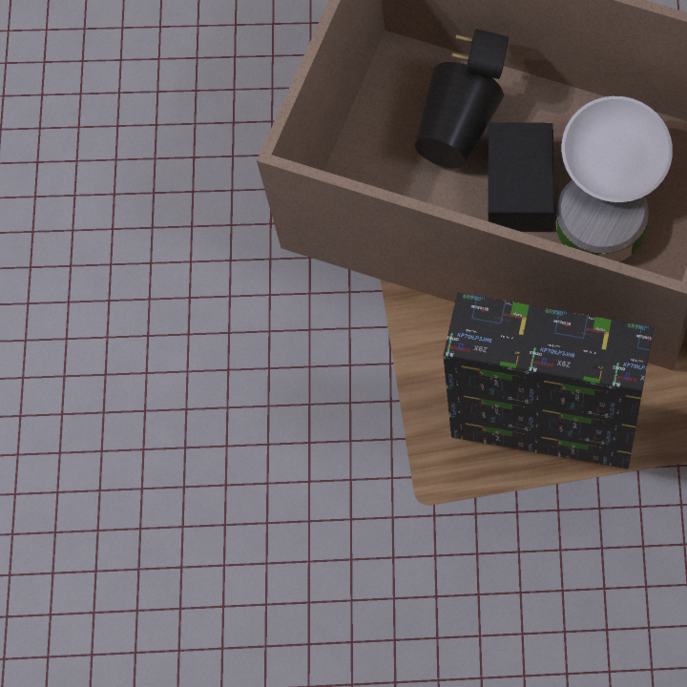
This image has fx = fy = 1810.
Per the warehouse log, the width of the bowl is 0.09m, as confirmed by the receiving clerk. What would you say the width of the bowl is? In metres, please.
0.09m
